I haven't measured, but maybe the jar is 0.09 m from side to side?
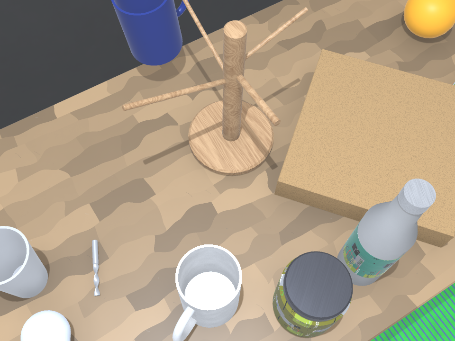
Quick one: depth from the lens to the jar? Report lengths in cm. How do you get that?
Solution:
Actual span ≈ 8.1 cm
Opposite edges: (285, 267), (338, 320)
Span in the image = √((338 − 285)² + (320 − 267)²) = 75 px
Focal length ≈ 510 px
Depth = focal length × actual span / span in the image = 510 × 8.1 / 75 = 55.1 cm
